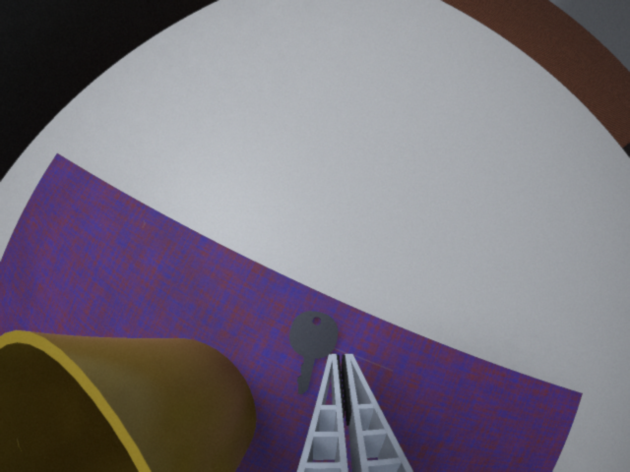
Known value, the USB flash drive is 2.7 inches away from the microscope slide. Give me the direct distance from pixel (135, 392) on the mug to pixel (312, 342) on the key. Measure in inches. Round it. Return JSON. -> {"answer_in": 4}
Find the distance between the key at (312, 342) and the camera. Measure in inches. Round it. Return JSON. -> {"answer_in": 5}
